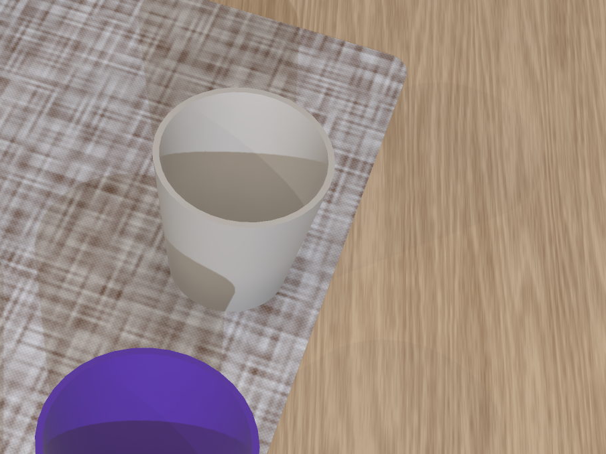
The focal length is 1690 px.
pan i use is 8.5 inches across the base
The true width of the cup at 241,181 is 3 inches.
